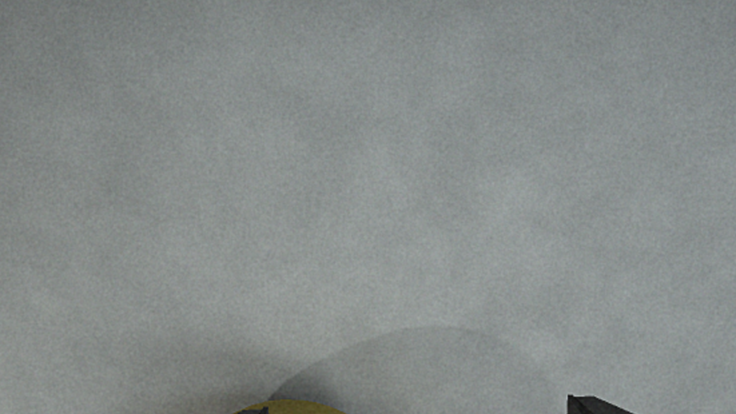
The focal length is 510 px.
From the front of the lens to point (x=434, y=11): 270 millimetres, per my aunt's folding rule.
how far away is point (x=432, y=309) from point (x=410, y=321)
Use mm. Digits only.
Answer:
18
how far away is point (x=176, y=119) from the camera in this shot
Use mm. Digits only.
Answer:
305
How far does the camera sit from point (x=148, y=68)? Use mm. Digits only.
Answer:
293
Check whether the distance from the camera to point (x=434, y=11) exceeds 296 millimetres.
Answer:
no
